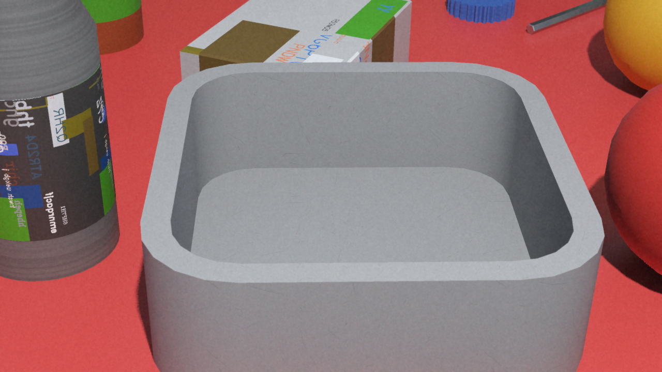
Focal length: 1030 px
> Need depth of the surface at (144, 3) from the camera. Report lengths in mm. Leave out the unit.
507
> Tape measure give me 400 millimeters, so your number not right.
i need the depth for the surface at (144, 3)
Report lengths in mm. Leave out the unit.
400
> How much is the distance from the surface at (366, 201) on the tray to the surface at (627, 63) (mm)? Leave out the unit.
106
